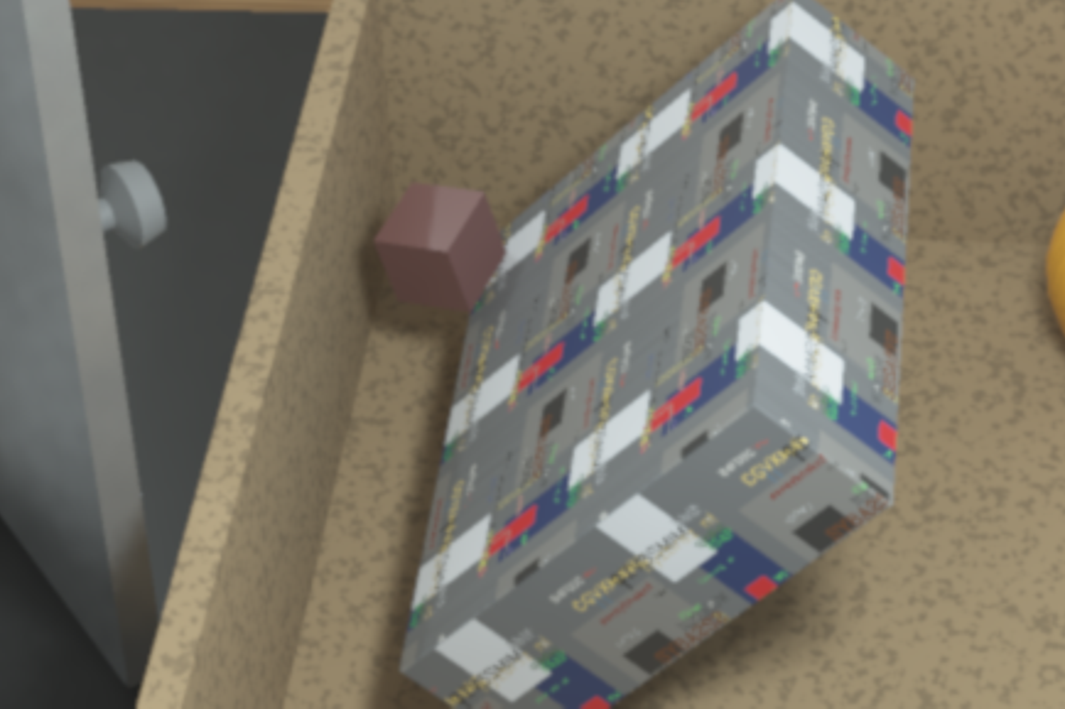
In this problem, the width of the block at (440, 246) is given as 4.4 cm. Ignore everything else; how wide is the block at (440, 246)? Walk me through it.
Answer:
Real size ≈ 4.4 cm (from the question)
Answer: 4.4 cm
